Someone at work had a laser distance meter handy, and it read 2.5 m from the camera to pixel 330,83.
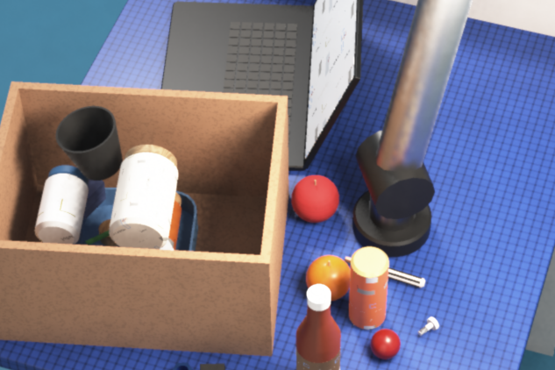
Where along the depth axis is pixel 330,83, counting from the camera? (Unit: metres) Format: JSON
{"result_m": 2.5}
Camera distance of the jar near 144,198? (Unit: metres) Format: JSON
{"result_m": 2.23}
